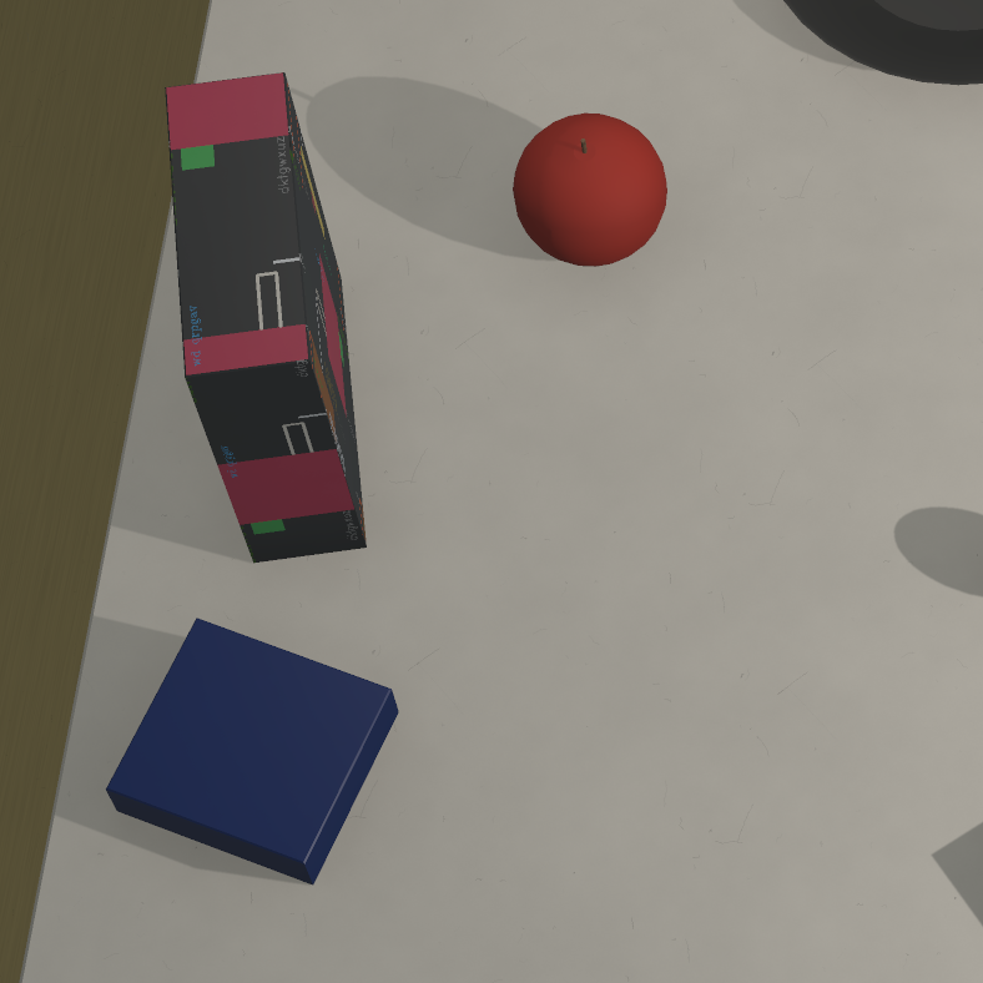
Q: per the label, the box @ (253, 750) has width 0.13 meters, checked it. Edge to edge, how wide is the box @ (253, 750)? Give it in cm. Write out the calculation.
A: Physical size ≈ 13.0 cm (from the question)
So the width is 13.0 cm.
